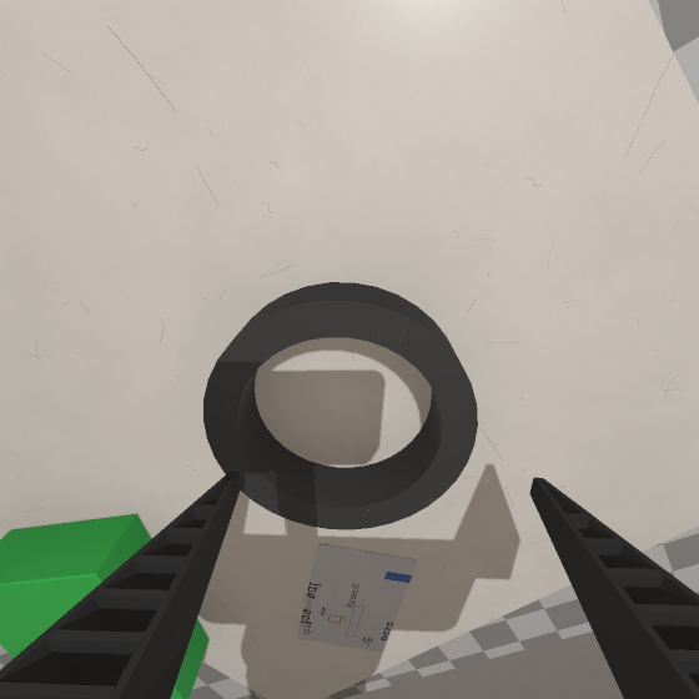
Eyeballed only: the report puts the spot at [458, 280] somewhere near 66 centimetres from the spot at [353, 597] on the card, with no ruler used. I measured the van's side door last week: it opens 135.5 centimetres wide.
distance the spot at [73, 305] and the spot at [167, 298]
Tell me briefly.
Roughly 3.9 centimetres in a straight line.

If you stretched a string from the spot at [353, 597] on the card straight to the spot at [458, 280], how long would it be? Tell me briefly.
Approximately 18.7 centimetres.

